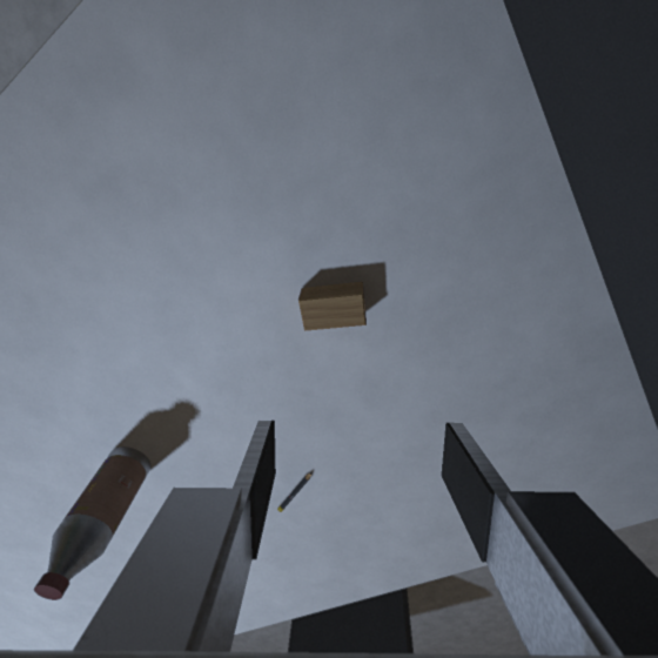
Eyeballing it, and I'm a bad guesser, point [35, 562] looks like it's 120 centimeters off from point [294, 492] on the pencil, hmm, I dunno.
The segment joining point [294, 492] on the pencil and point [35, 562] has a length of 55 centimeters.
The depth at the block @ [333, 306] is 39 centimeters.
